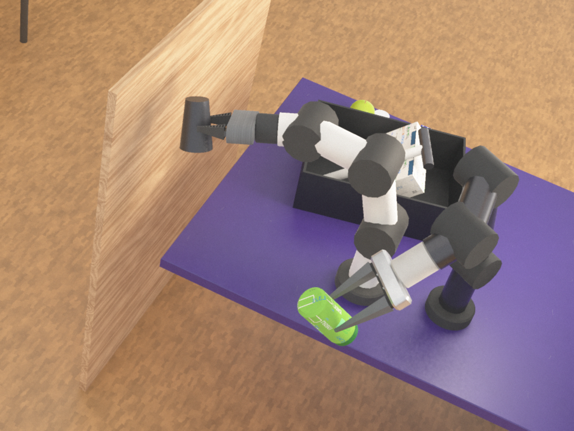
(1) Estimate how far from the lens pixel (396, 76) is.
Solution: 4.04 m.
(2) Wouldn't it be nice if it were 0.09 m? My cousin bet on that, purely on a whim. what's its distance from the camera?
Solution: 4.04 m.
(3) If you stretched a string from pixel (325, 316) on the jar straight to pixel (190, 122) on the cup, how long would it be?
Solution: 0.57 m.
